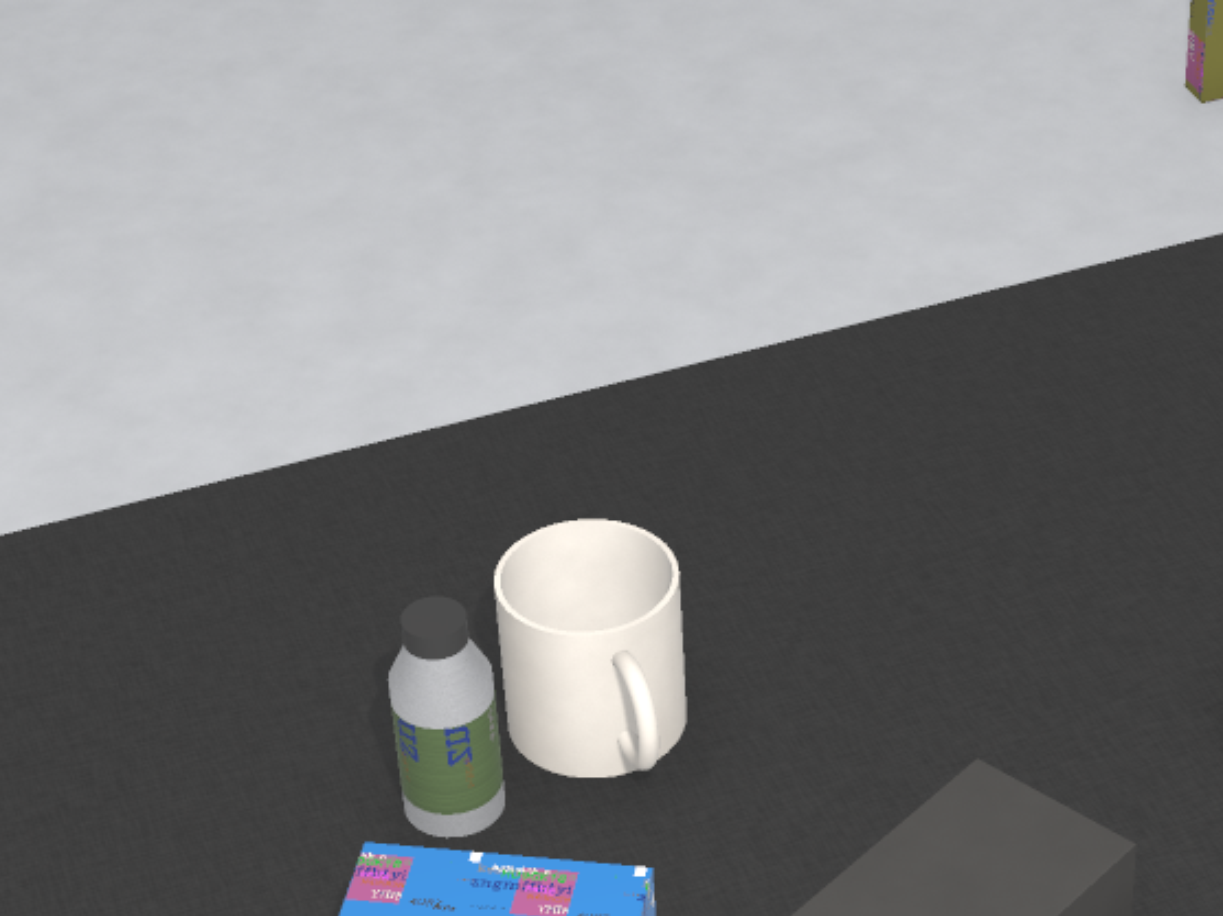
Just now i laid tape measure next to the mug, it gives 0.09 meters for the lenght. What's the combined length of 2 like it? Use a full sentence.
Going by the figure you gave, it's 0.18 meters.
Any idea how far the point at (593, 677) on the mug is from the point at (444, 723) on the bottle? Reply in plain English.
Straight-line distance, the point at (593, 677) on the mug to the point at (444, 723) on the bottle: 0.06 meters.
